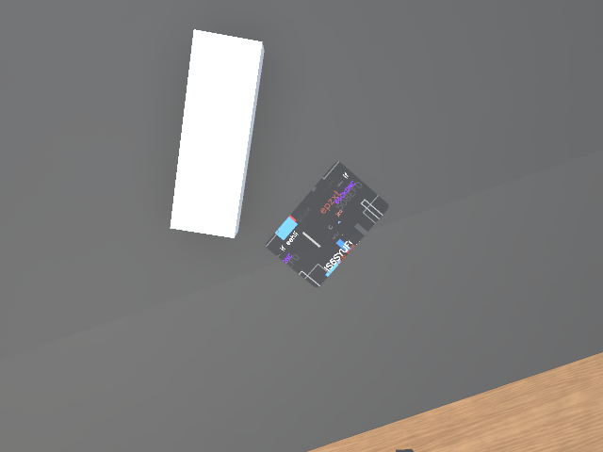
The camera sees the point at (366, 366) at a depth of 0.37 metres.
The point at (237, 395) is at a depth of 0.37 metres.
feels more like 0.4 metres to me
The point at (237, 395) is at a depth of 0.37 metres.
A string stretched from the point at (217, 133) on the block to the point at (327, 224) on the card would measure 0.11 metres.
